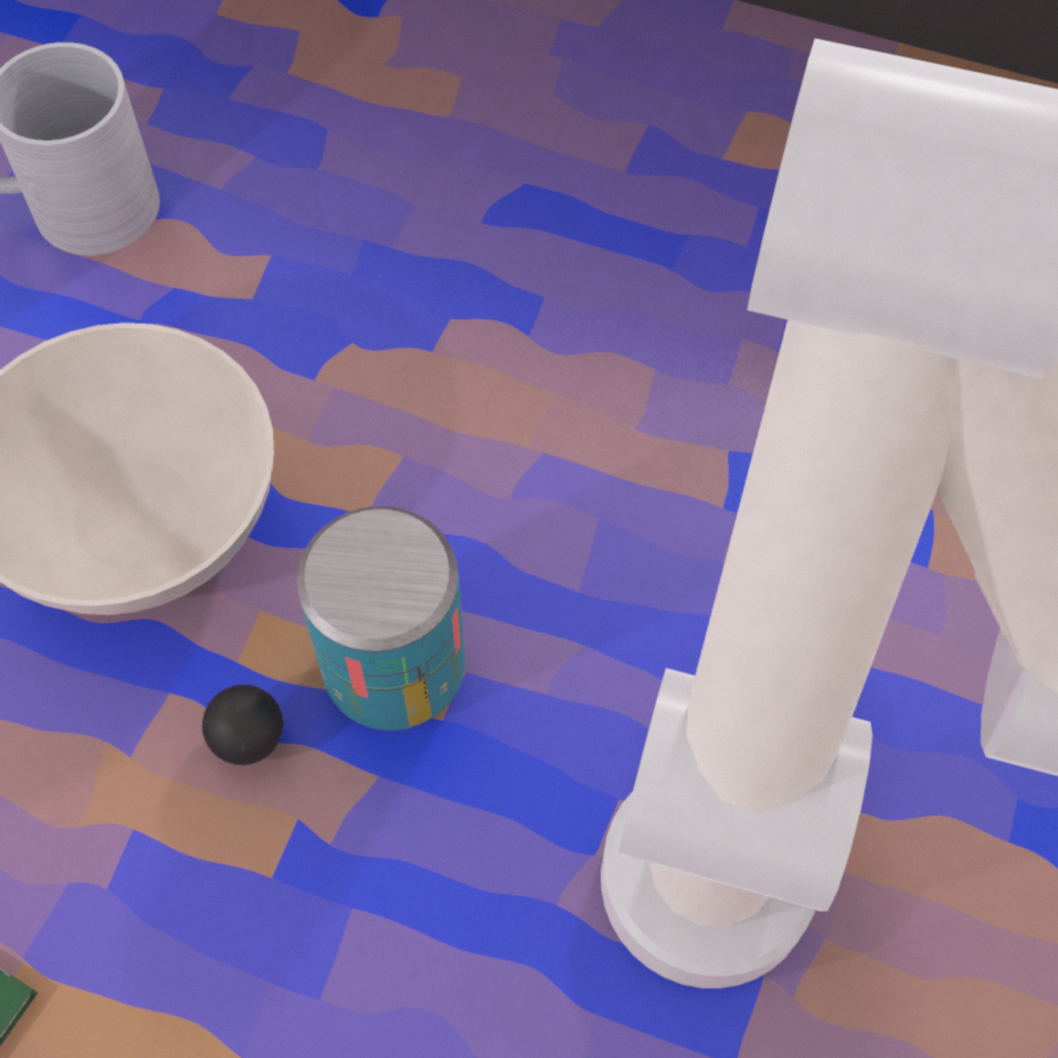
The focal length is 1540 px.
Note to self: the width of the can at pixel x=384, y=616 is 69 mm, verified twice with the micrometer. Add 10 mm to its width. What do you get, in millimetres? 79 mm
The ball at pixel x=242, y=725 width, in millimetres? 38 mm
